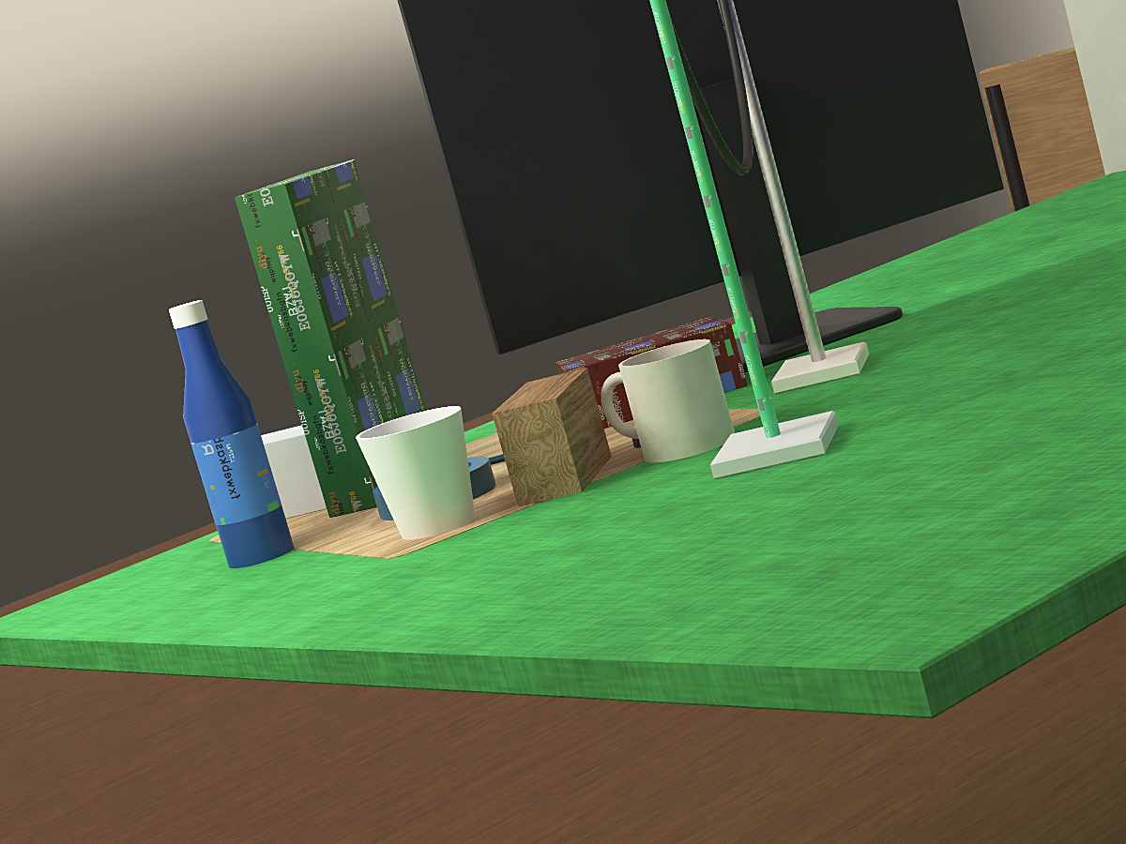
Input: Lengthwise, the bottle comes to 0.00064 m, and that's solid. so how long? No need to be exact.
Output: It looks closer to 0.2 m, so I'd double-check that 0.00064 m.
